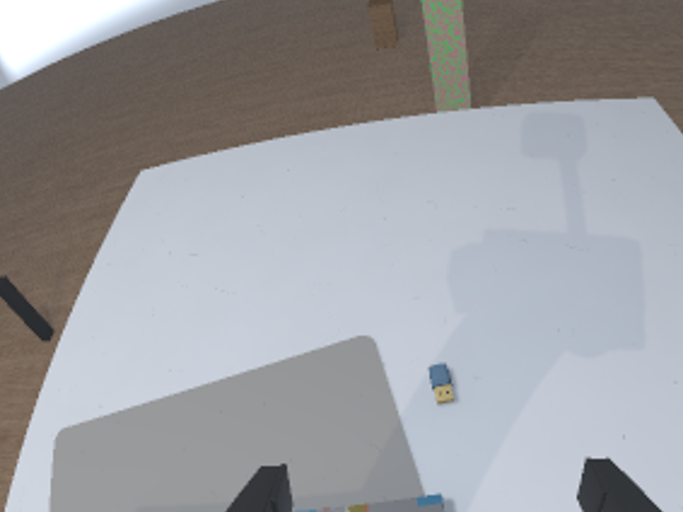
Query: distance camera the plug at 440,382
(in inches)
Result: About 13.5 inches.
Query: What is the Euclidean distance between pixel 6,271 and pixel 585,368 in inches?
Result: About 88 inches.
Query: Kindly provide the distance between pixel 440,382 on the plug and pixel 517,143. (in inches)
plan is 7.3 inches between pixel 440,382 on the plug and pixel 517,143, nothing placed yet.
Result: About 12.4 inches.
